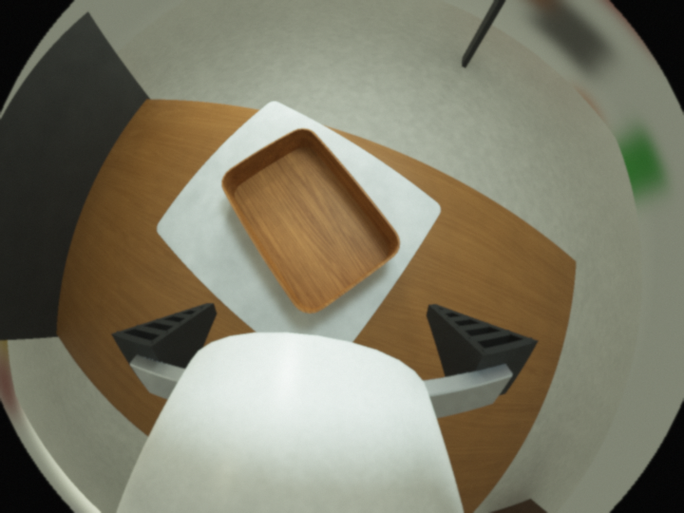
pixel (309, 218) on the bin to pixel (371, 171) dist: 15 centimetres.
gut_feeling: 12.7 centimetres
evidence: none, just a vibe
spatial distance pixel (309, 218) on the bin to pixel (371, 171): 15 centimetres.
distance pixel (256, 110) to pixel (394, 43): 181.6 centimetres.
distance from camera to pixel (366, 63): 121.9 centimetres.
